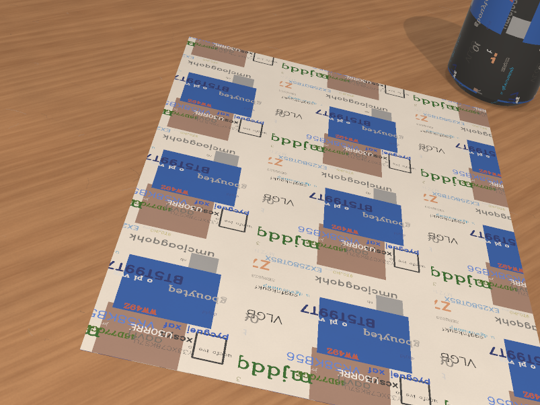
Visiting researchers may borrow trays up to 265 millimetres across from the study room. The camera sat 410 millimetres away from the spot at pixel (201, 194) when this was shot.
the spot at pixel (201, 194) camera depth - 410 millimetres
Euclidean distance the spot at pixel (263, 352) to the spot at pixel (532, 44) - 275 millimetres
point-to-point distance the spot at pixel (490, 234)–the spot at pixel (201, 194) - 140 millimetres
